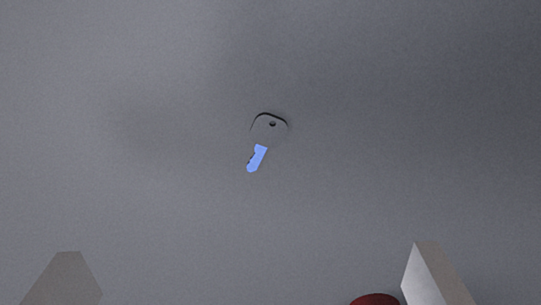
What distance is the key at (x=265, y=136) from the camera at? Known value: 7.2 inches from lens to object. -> 7.2 inches.
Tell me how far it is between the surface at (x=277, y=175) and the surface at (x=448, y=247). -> About 6 inches.
